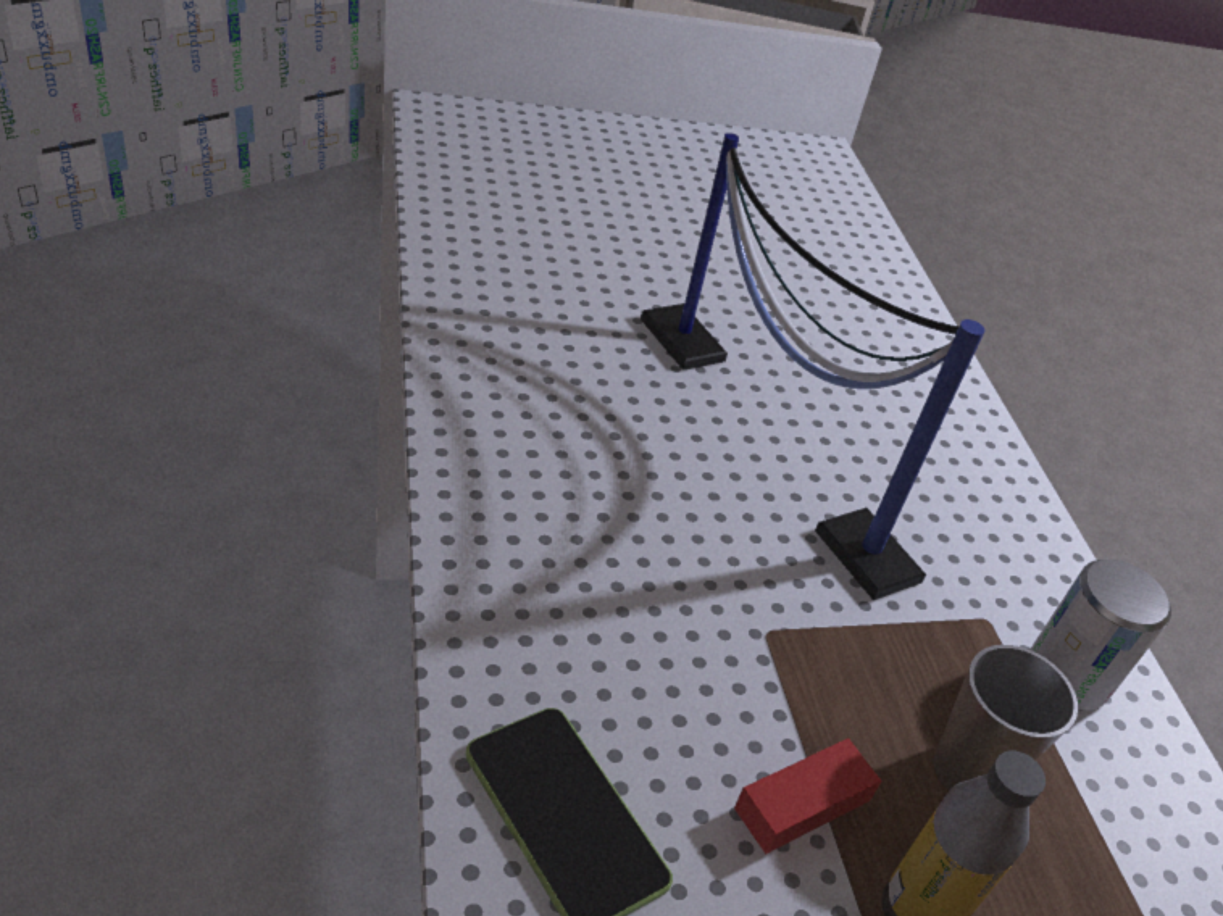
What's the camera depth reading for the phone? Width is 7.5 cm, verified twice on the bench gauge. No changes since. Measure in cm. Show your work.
Actual size: about 7.5 cm (from the question)
Endpoints: (520, 846), (615, 788)
Apparent size = sqrt((615 - 520)^2 + (846 - 788)^2) = 111 px
Focal length: about 1120 px
Distance from the camera = focal length * actual size / apparent size = 1120 * 7.5 / 111 = 75.7 cm
